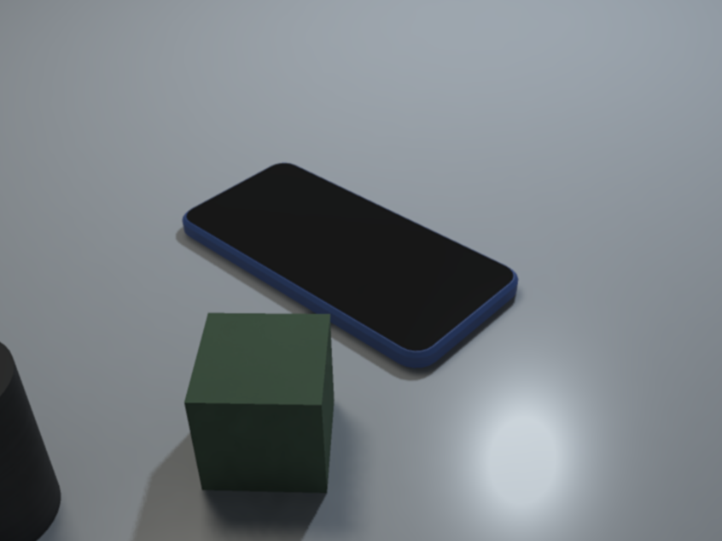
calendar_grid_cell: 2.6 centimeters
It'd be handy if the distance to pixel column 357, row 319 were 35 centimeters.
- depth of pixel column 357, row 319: 32 centimeters
